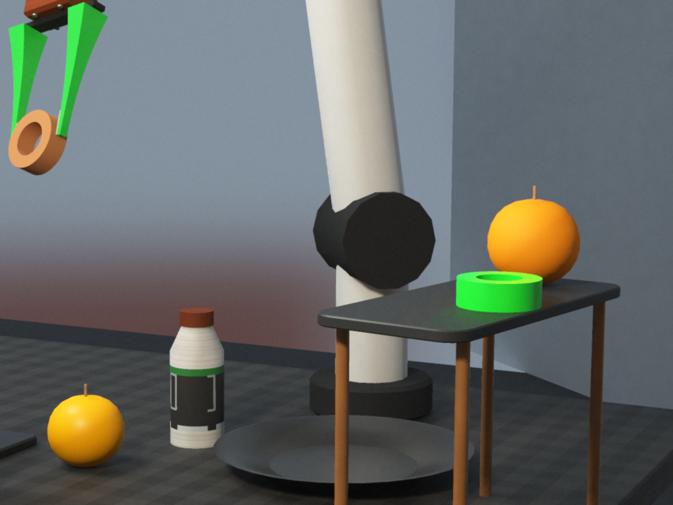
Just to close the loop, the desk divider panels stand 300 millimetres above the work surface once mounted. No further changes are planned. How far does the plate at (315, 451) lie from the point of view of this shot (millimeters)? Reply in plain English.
The camera sees the plate at (315, 451) at a depth of 1255 millimetres.
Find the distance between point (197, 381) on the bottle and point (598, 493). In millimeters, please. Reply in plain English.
From point (197, 381) on the bottle to point (598, 493) it is 372 millimetres.
